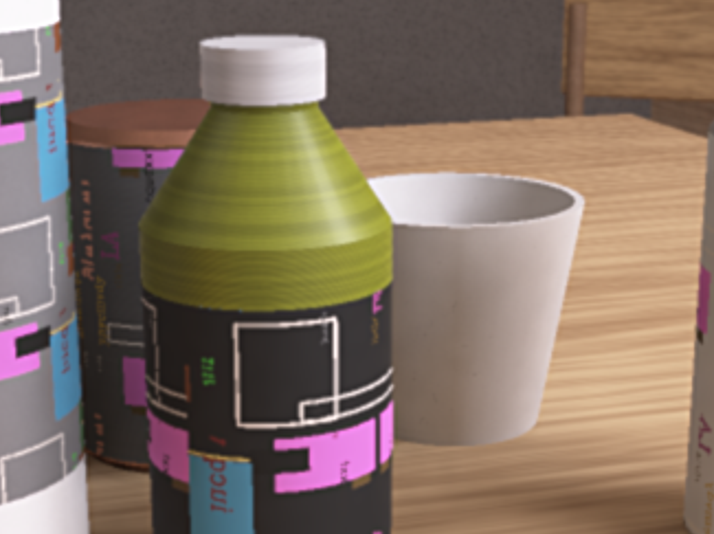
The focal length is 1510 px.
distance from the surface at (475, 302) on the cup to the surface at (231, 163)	146 millimetres
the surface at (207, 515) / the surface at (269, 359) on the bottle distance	44 millimetres
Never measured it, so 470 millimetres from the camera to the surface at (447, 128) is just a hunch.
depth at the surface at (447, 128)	1131 millimetres
